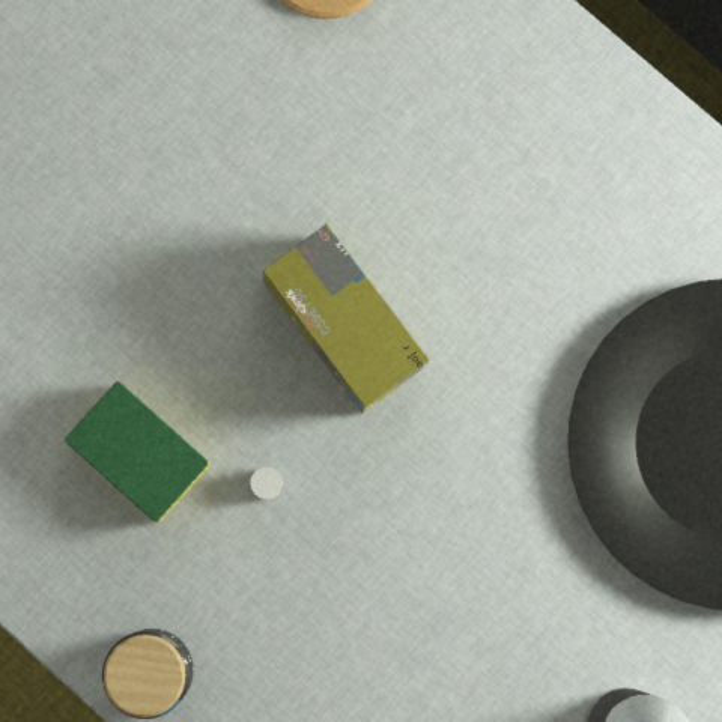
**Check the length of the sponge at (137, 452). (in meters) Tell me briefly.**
0.1 m.

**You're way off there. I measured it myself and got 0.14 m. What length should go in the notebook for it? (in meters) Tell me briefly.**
It's 0.14 m, as stated.

